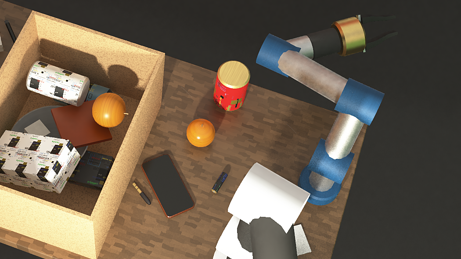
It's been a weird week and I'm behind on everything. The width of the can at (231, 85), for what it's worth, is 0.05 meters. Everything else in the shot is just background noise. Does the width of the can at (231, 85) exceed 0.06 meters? no
